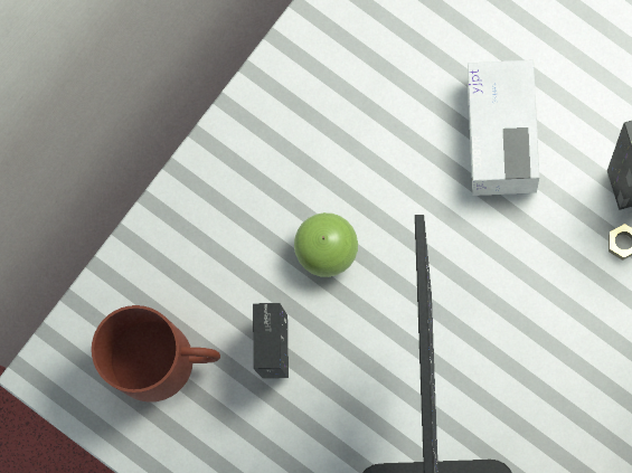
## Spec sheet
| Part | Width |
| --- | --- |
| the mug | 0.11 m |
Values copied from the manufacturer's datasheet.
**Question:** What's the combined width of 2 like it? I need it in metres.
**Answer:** 0.22 m

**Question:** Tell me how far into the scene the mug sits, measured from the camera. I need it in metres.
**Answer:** 1.92 m

